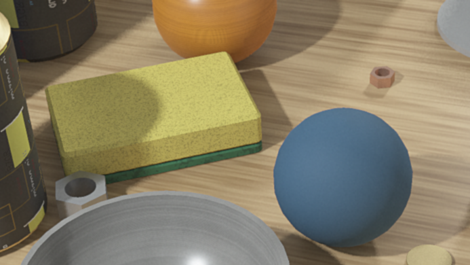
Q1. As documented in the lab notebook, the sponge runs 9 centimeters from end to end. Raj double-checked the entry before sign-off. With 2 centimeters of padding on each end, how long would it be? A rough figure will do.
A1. 13 centimeters

